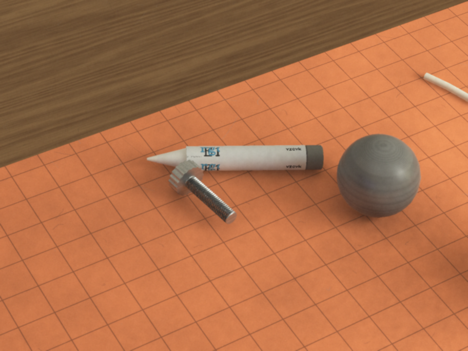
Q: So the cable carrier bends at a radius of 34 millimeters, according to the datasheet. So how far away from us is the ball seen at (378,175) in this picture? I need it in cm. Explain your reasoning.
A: Actual span ≈ 5.5 cm
Opposite edges: (337, 175), (420, 175)
Span in pixels = 420 − 337 = 83 px
Focal length ≈ 1210 px
Depth = focal length × actual span ÷ span in pixels = 1210 × 5.5 ÷ 83 = 80.2 cm
